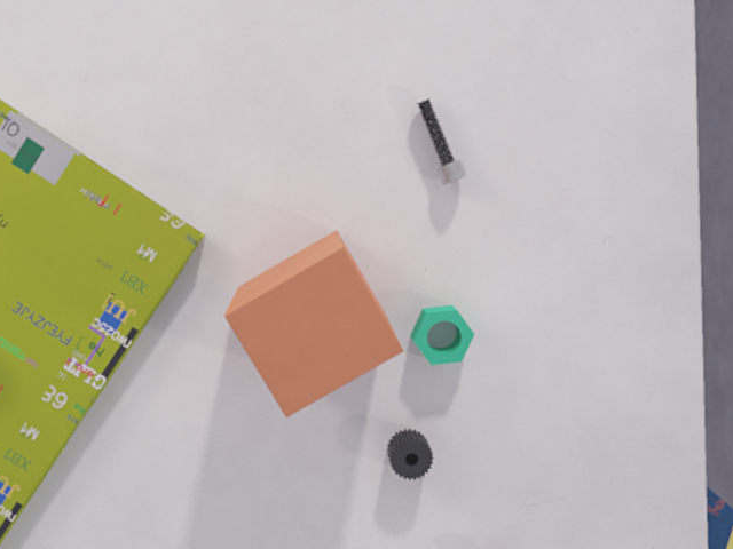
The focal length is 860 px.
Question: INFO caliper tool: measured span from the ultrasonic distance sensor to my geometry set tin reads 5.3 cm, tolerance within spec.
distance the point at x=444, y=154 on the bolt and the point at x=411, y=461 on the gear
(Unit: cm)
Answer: 15 cm

